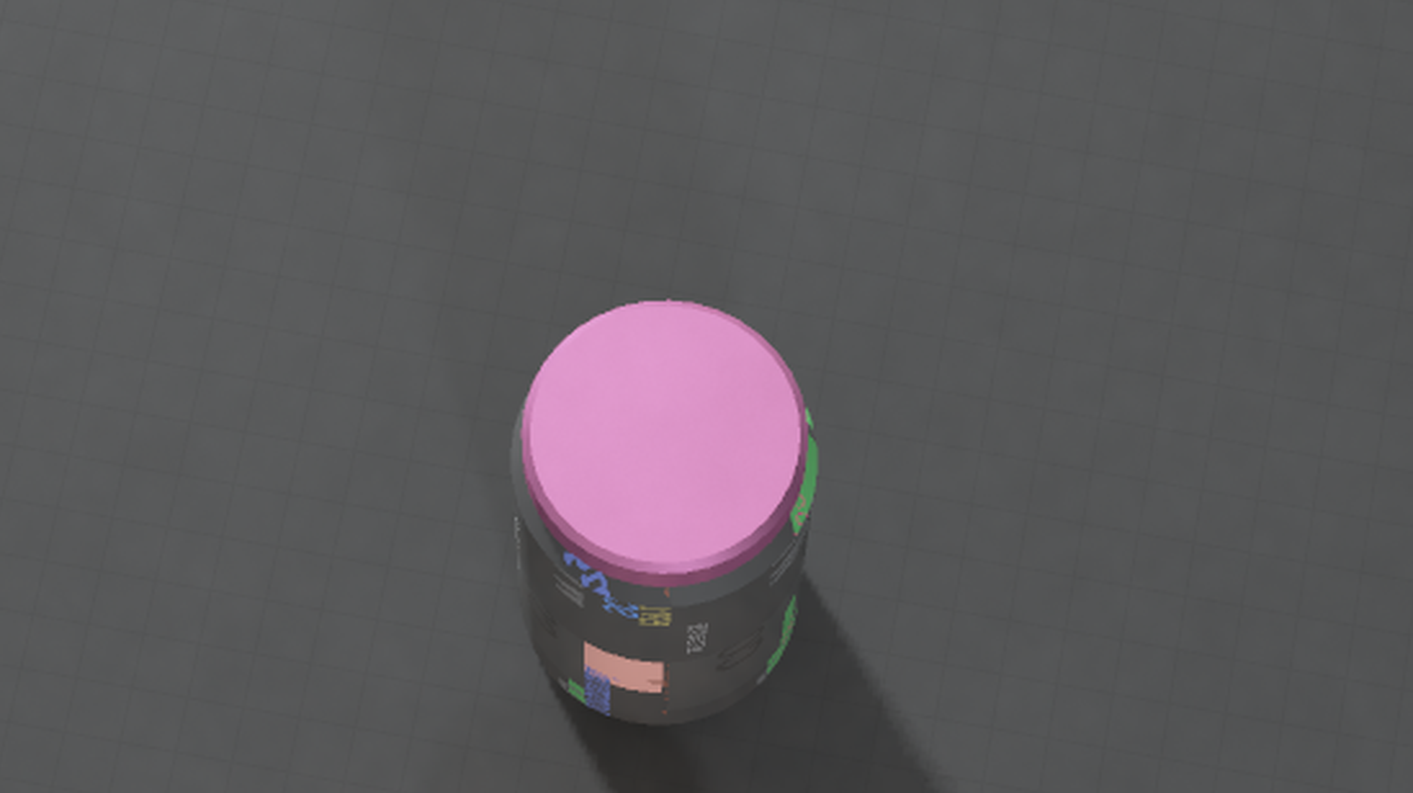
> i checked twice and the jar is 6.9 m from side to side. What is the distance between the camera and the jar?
About 101.8 cm
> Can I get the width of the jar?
I think there's been a mix-up: it looks like 6.9 cm, not 6.9 m.
